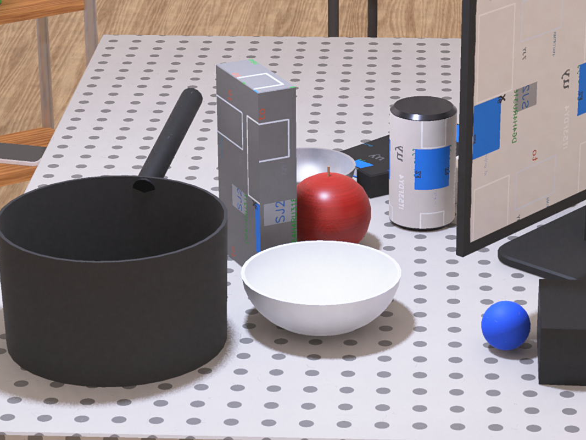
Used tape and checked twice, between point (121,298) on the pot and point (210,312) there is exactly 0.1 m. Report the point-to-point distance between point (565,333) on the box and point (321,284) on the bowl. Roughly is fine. 0.3 m
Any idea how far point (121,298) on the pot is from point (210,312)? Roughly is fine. 0.1 m
